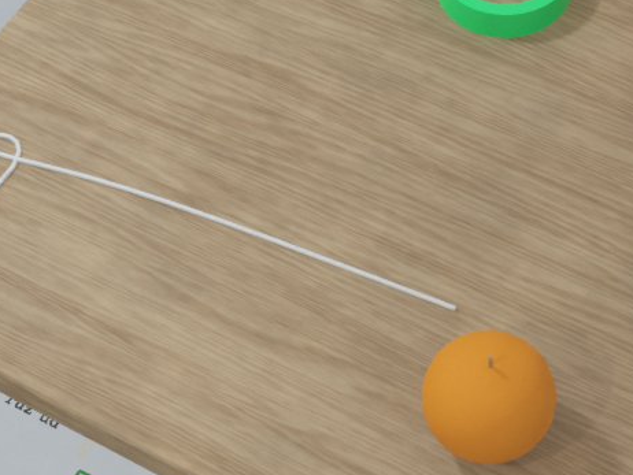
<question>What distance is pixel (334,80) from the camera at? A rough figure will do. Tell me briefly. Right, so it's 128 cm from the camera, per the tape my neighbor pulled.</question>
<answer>128 cm, going by the figure you gave.</answer>
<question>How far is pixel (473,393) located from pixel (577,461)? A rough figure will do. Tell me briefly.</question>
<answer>10 cm</answer>
